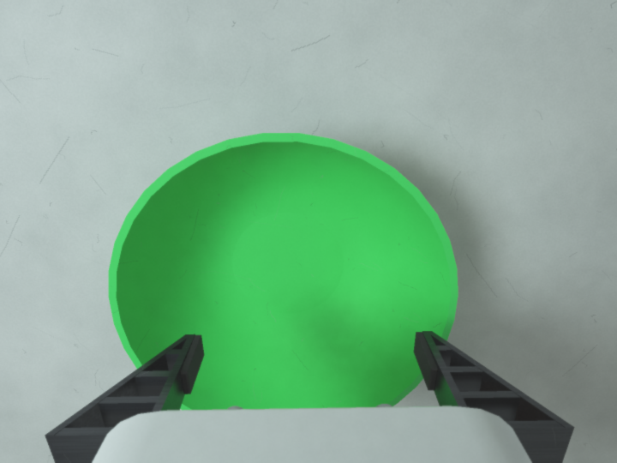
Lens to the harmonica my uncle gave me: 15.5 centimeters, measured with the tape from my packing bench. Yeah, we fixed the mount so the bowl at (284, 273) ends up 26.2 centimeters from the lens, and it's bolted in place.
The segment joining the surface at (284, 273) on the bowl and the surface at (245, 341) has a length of 5.5 centimeters.
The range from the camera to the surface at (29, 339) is 28.2 centimeters.
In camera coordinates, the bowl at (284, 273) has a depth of 26.2 centimeters.
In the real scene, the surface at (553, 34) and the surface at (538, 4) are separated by 1.8 centimeters, point to point.
